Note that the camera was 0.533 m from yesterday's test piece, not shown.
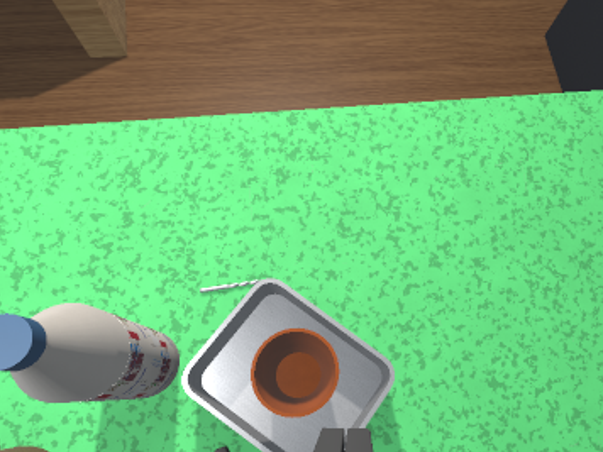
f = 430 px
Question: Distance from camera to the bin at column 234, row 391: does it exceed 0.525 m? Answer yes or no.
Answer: no

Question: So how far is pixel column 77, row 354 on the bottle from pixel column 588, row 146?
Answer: about 0.588 m

